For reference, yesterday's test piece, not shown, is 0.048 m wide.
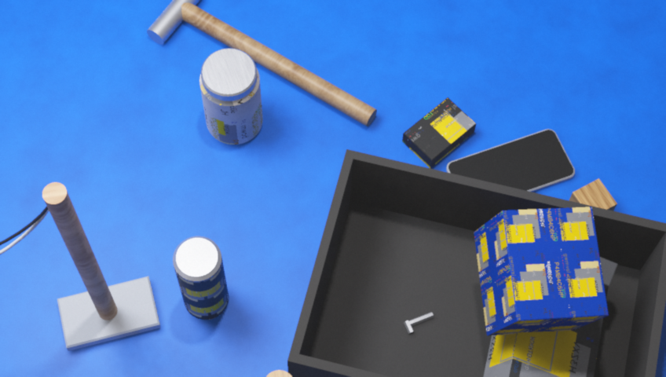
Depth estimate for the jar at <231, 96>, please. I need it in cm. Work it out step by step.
Actual size ≈ 7.0 cm
Edge pixels: (201, 98), (260, 94)
Apparent size = sqrt((260 - 201)^2 + (98 - 94)^2) = 59 px
Focal length ≈ 1210 px
Distance from the camera = focal length * actual size / apparent size = 1210 * 7.0 / 59 = 143.6 cm
